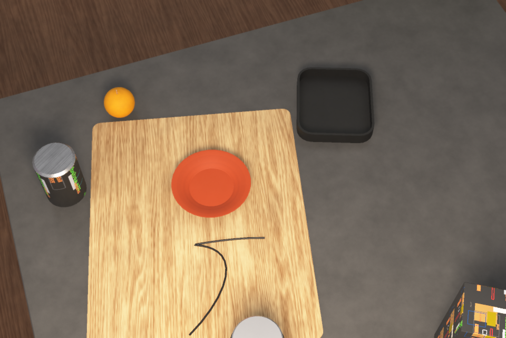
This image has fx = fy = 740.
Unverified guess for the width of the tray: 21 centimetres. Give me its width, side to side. Roughly 15 centimetres.
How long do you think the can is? Maybe 12 centimetres.
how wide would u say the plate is I'd put it at 15 centimetres.
